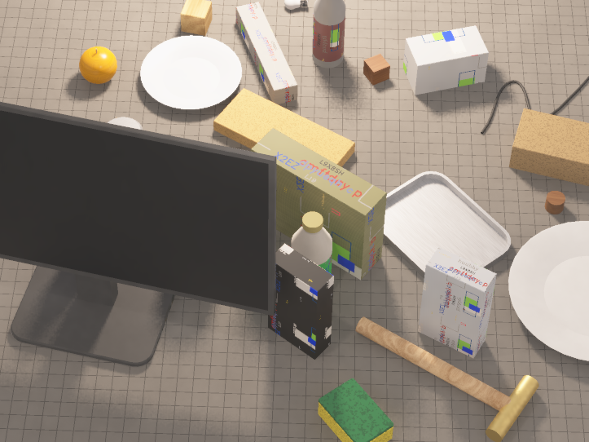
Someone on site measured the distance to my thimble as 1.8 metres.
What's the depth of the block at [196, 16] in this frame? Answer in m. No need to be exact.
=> 2.9 metres.
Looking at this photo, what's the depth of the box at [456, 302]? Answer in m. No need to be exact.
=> 2.4 metres.
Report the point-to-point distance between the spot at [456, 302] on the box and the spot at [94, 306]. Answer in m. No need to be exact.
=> 0.5 metres.
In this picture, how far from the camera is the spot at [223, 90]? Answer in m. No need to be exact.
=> 2.8 metres.
